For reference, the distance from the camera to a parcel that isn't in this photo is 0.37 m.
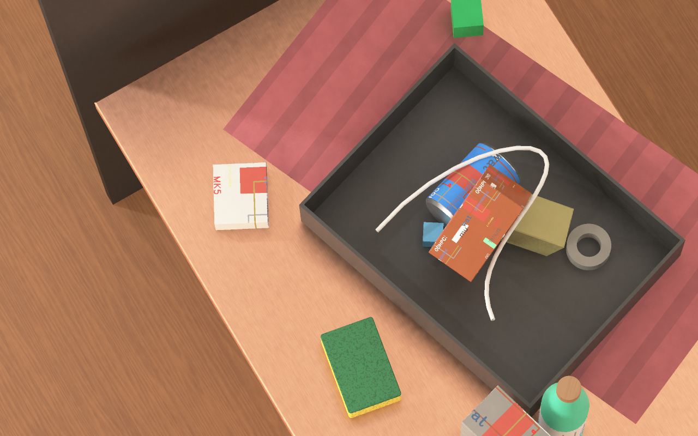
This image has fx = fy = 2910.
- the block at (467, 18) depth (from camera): 3.88 m
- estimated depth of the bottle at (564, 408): 3.58 m
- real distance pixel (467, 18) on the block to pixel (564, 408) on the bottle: 0.59 m
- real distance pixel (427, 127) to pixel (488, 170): 0.19 m
